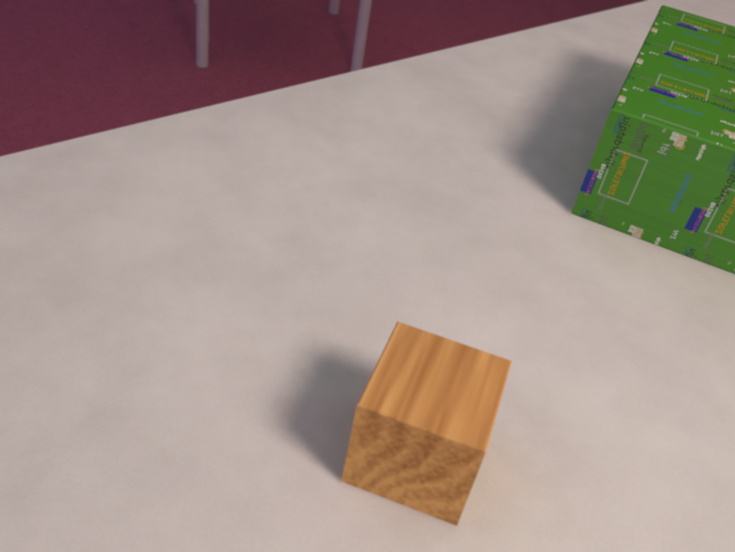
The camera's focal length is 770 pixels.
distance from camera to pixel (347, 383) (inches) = 11
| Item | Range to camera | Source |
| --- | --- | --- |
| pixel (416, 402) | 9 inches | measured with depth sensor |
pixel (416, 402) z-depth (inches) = 9
